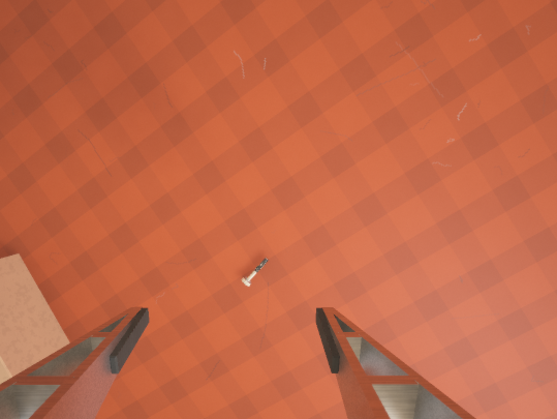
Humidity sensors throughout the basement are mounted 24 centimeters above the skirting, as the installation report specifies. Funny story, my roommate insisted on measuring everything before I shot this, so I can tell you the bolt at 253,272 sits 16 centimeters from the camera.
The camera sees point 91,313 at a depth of 17.1 centimeters.
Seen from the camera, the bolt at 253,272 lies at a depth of 16 centimeters.
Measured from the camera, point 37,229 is 16.8 centimeters away.
